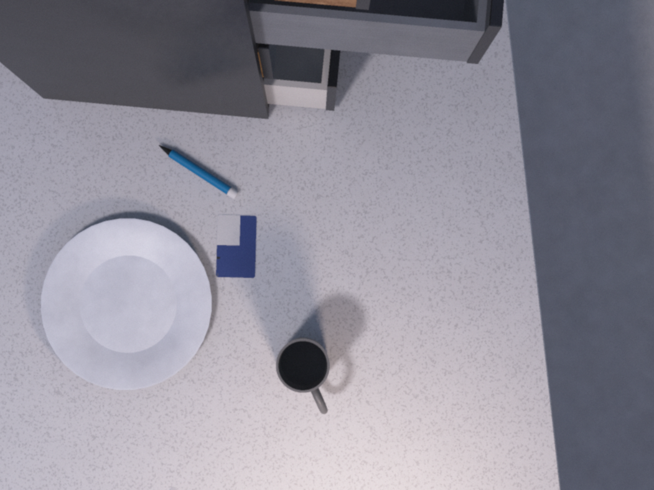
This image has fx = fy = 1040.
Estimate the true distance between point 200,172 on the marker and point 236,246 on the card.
11.3 cm
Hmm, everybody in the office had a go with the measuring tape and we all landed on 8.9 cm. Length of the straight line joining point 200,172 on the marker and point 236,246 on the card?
8.9 cm
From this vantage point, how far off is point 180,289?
112.2 cm
